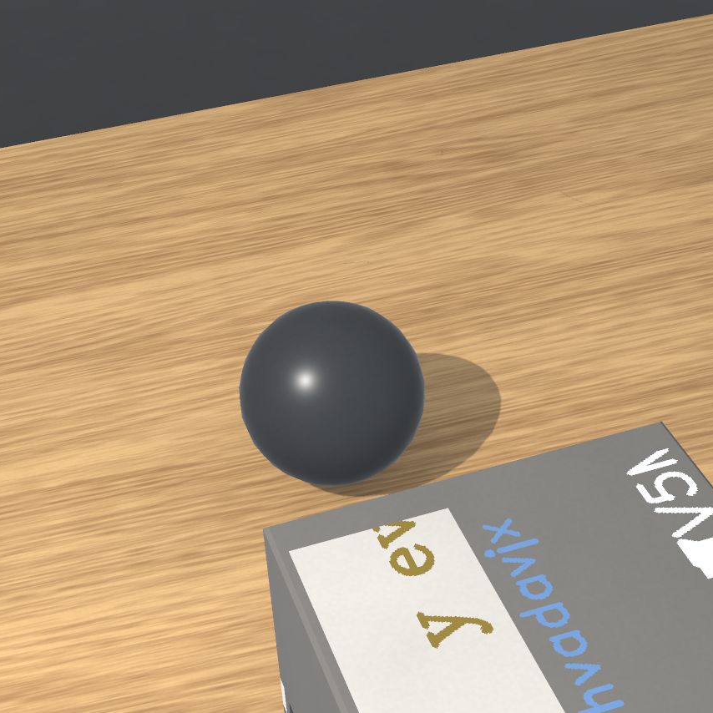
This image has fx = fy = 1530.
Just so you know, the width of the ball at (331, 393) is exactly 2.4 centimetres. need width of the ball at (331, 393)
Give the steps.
Physical size ≈ 2.4 cm (from the question)
No estimate is needed, so the answer is 2.4 cm.
